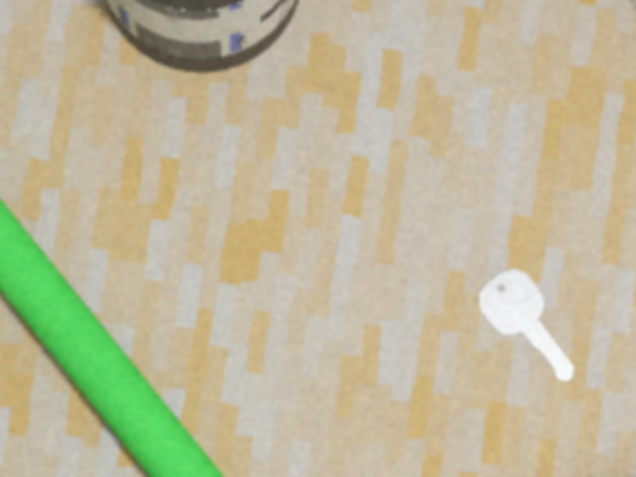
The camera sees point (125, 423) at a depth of 1.99 m.
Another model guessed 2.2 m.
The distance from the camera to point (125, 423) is 1.99 m.
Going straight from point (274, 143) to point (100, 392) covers 0.13 m.
